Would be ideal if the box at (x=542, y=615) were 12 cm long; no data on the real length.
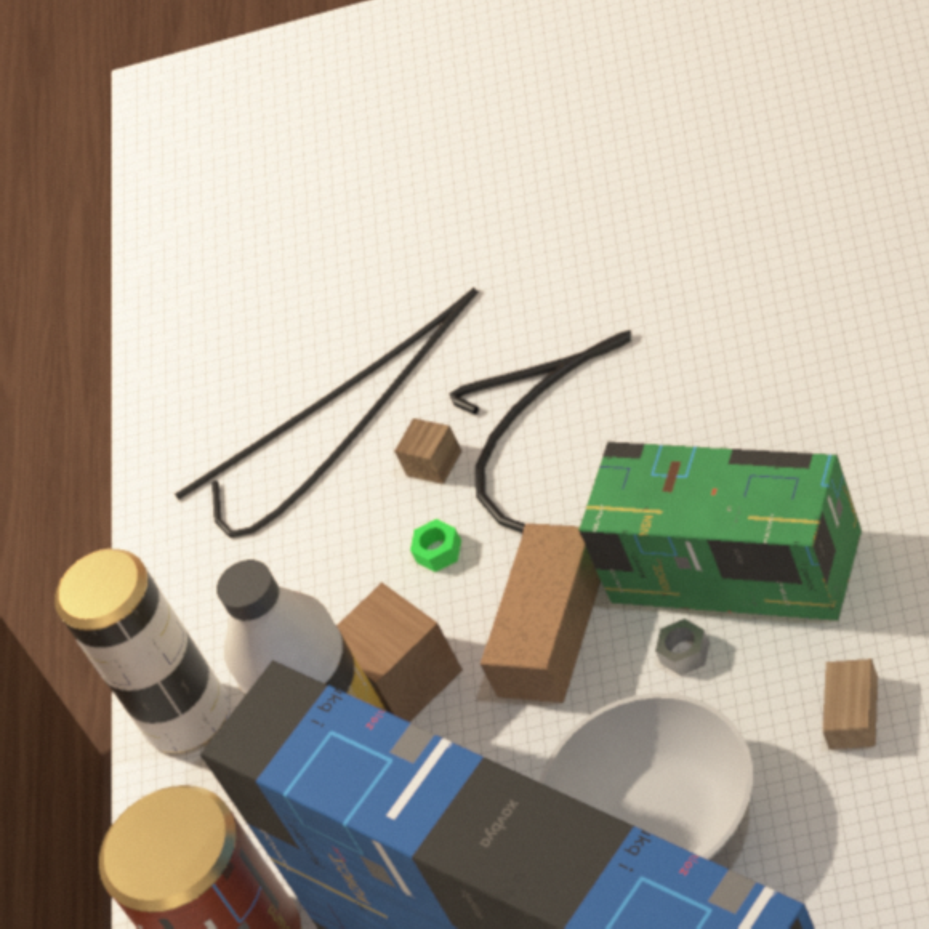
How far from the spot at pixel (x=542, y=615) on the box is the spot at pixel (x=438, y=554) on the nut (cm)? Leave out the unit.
10

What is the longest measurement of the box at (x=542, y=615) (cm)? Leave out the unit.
10

